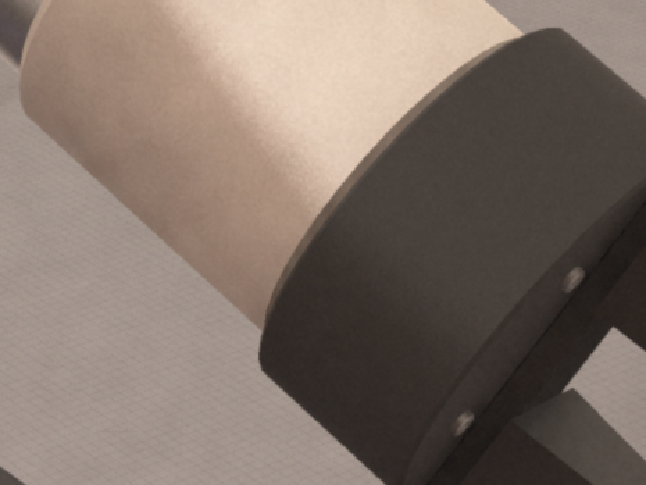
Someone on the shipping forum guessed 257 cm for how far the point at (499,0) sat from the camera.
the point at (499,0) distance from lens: 332.2 cm
